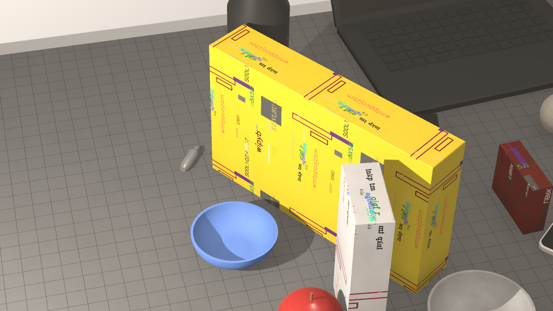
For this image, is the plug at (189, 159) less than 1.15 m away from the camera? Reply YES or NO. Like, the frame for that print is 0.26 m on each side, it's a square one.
NO
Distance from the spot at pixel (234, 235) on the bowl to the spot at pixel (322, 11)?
0.61 m
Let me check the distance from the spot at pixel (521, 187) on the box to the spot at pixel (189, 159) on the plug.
0.41 m
